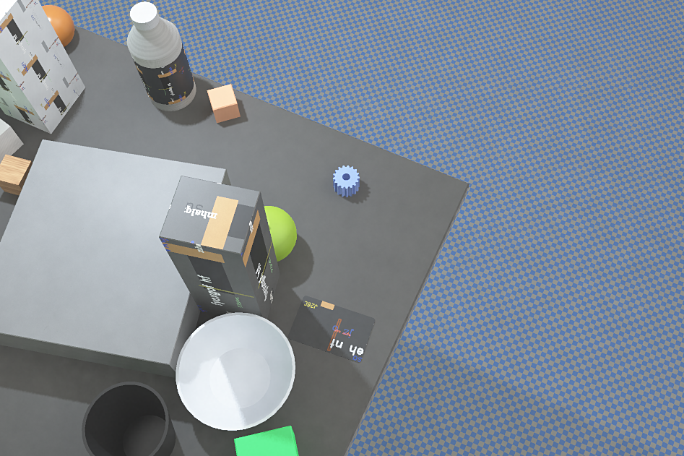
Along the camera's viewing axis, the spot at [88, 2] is 80.9 inches out.
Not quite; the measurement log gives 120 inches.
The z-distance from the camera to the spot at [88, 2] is 120 inches.
